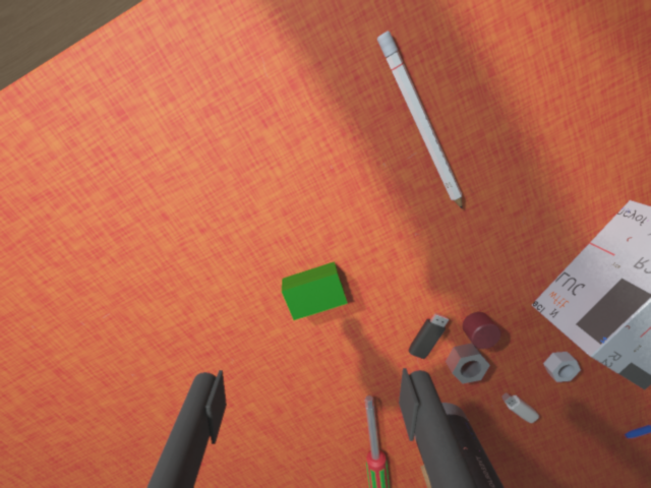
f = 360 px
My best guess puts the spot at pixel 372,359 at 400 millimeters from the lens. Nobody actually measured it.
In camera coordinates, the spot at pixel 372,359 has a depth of 353 millimeters.
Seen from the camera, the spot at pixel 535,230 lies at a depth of 314 millimeters.
